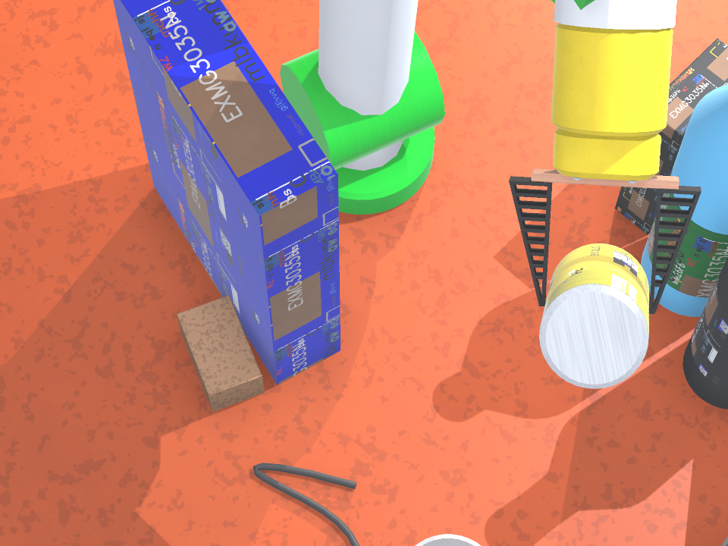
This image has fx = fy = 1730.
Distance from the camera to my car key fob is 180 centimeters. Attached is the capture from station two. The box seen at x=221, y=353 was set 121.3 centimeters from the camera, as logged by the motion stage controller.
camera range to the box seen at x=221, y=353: 121.3 centimeters
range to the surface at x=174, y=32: 104.8 centimeters
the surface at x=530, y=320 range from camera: 126.2 centimeters
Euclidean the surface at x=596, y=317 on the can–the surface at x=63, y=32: 62.1 centimeters
